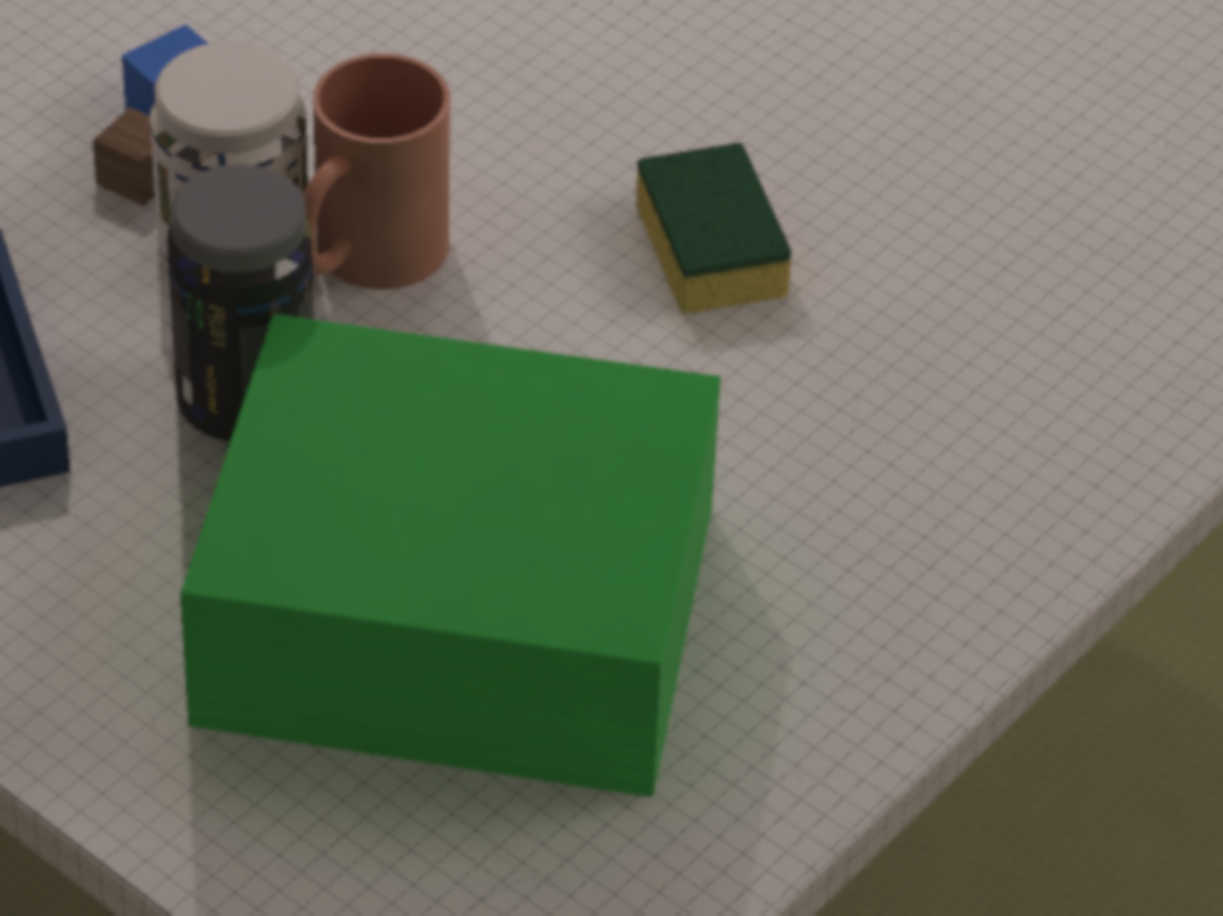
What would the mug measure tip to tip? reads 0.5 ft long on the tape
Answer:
0.5 ft
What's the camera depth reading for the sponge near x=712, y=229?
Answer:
8.6 ft
